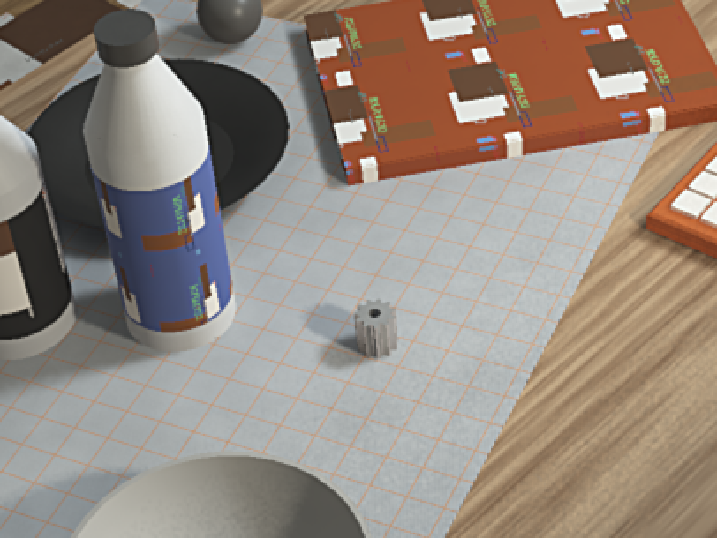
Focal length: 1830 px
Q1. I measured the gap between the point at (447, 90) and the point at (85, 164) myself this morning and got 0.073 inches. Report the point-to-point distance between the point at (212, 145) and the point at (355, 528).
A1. Roughly 13.5 inches.

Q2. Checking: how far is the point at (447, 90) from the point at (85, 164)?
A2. Roughly 8.8 inches. The 0.073 inches figure must have the wrong number or unit.

